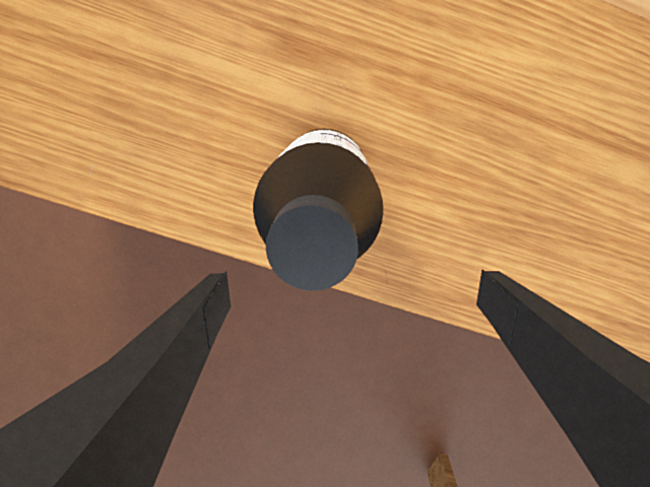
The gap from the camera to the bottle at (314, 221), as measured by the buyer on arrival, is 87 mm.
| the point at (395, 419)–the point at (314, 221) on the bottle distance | 1000 mm |
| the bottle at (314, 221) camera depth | 87 mm |
